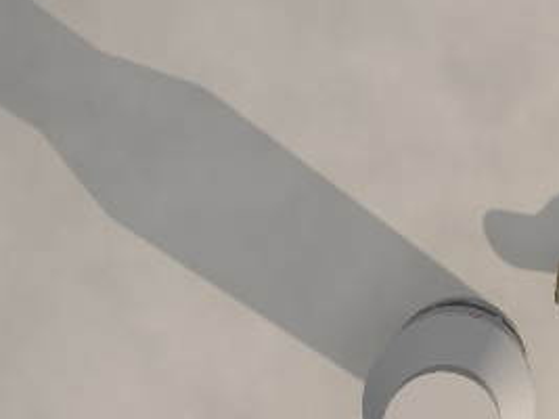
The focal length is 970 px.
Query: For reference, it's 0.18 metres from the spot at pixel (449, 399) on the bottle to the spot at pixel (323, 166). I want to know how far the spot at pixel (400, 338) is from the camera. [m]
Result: 0.344
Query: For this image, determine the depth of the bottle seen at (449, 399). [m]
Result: 0.299
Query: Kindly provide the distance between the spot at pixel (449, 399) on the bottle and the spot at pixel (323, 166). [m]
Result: 0.18
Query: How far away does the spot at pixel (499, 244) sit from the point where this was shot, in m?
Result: 0.44
